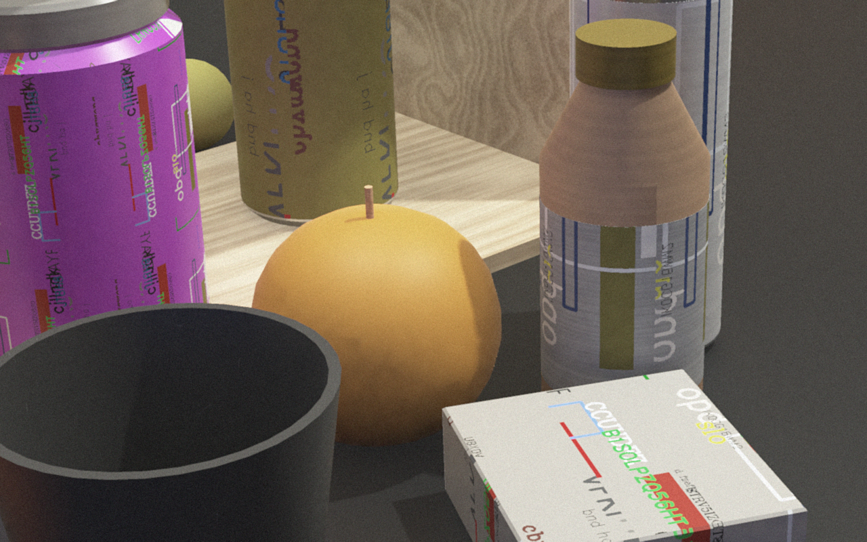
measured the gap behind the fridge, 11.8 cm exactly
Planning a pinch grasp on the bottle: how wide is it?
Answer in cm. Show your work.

Distance from the camera ≈ 51.9 cm
Edge pixels: (539, 205), (708, 205)
Size in pixels = 708 - 539 = 169 px
Focal length ≈ 1700 px
True size = distance from the camera × size in pixels / focal length = 51.9 × 169 / 1700 = 5.2 cm
